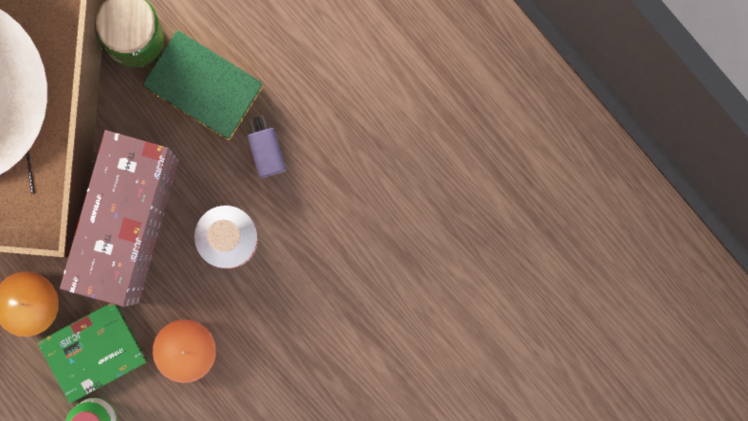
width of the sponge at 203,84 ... 0.07 metres
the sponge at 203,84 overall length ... 0.1 metres
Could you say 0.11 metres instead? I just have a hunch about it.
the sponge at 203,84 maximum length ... 0.1 metres
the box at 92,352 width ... 0.09 metres
